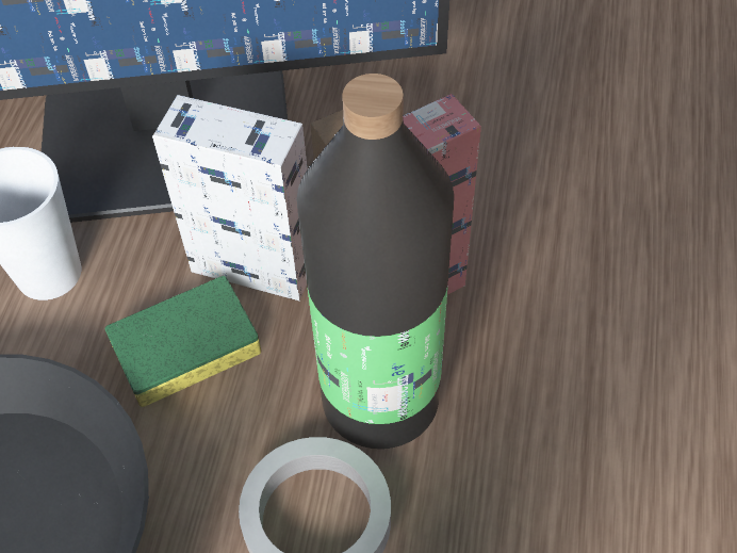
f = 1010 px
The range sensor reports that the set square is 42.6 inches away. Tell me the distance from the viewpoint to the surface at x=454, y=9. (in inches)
39.5 inches

